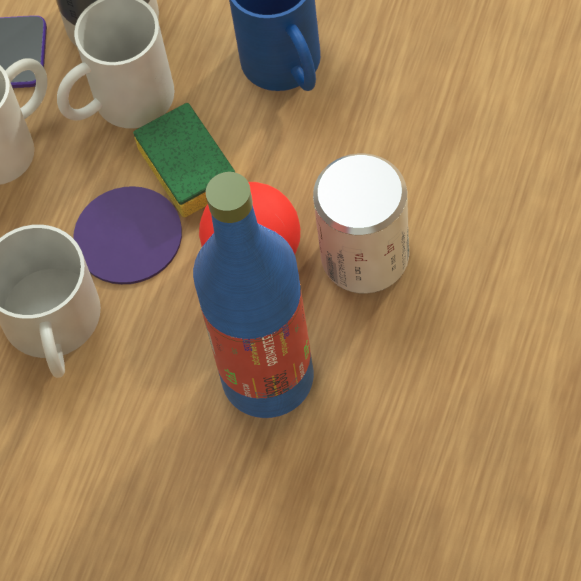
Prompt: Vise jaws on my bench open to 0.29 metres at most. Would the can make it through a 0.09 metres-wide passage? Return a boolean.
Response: true

